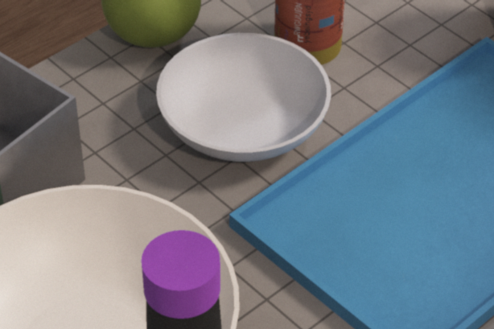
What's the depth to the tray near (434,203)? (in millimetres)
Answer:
around 950 millimetres
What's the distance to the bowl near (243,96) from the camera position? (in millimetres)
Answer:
around 1021 millimetres
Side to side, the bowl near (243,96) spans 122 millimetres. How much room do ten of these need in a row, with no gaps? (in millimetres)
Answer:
1220 millimetres
